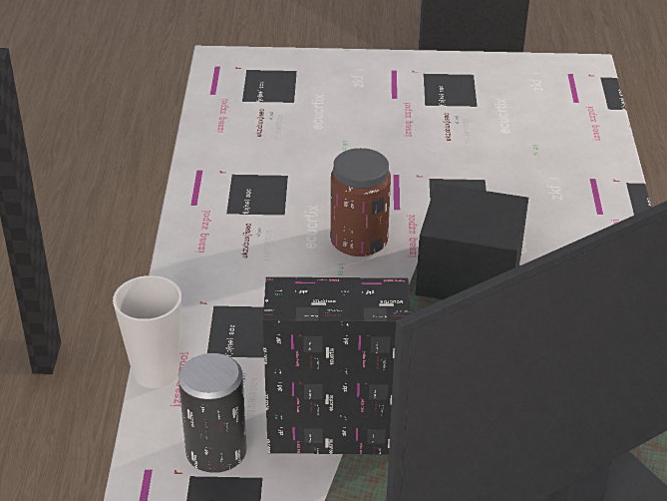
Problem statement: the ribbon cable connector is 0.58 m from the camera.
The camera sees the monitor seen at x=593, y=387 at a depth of 1.165 m.
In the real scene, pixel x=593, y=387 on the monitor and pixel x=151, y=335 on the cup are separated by 0.504 m, point to point.
